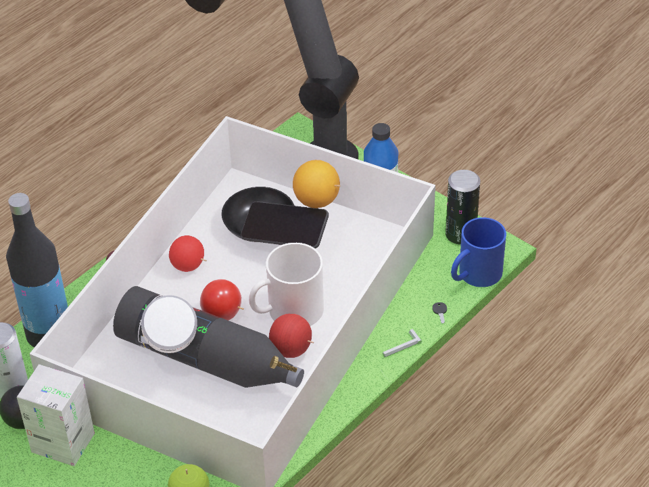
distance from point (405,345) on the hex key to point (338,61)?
0.5 m

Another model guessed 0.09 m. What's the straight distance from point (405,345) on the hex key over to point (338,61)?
0.5 m

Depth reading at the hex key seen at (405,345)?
2.42 m

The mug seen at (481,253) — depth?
2.46 m

